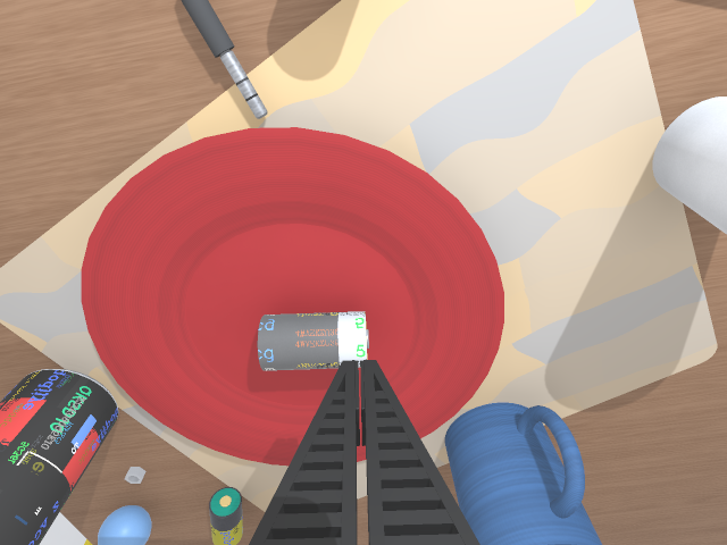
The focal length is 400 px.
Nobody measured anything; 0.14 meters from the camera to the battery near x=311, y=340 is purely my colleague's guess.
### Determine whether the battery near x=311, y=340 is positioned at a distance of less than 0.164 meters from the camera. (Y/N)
N.

